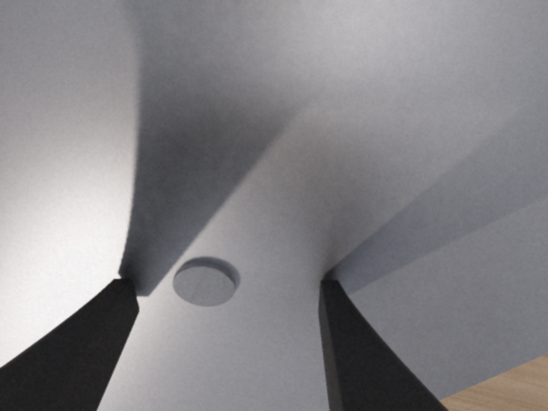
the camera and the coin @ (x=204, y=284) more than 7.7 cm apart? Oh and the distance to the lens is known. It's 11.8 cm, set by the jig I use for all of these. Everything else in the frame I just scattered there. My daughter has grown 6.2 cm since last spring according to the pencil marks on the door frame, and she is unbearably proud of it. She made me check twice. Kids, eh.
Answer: Yes
